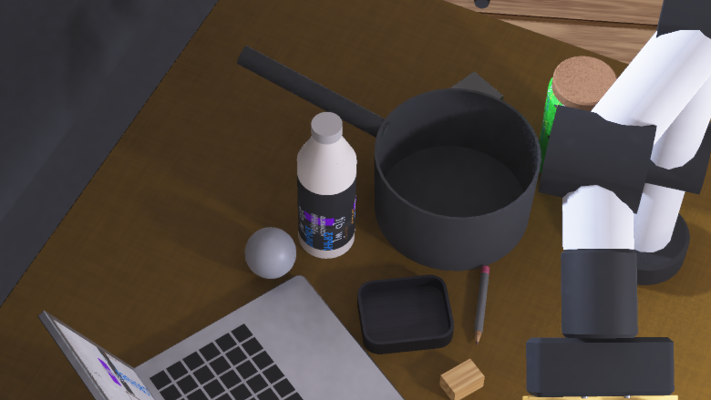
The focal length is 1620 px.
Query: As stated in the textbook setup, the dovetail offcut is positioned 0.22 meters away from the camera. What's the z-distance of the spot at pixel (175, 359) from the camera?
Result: Close to 1.6 meters.
